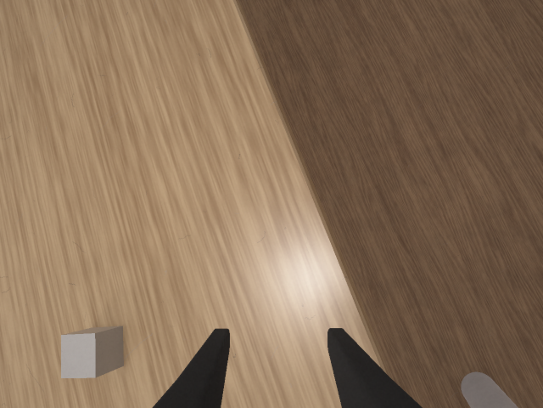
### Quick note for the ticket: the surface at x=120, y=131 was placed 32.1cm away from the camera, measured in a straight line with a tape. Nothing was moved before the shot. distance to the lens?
That's given as 32.1cm.

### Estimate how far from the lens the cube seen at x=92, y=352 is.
The camera is 26.4cm from the cube seen at x=92, y=352.

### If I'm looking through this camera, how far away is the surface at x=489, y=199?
The camera is 110.3cm from the surface at x=489, y=199.

